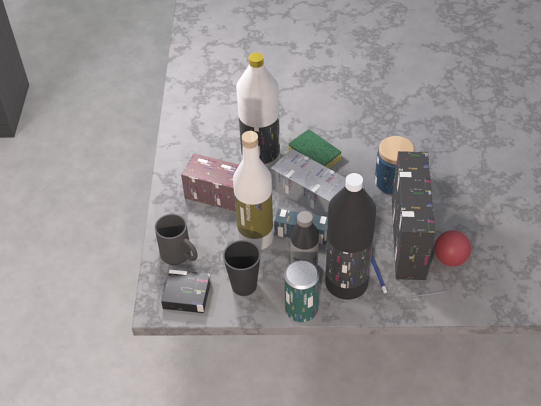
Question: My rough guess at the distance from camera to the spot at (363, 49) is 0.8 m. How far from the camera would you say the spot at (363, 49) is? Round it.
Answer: The depth is 2.2 m.

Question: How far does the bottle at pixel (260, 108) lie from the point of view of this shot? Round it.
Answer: 1.8 m, roughly.

